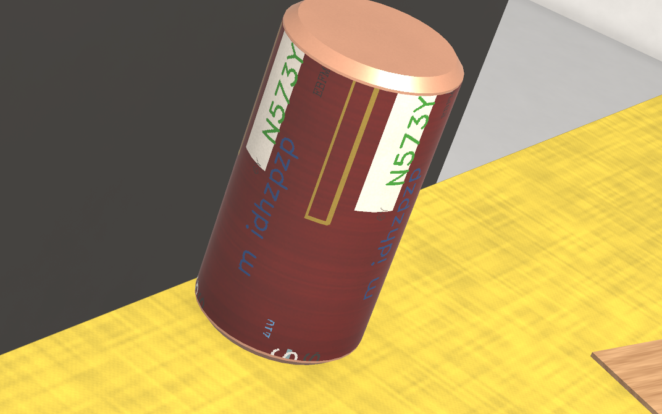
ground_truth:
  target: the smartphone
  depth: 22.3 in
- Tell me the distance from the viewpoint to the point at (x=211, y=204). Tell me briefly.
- Roughly 43.7 in.
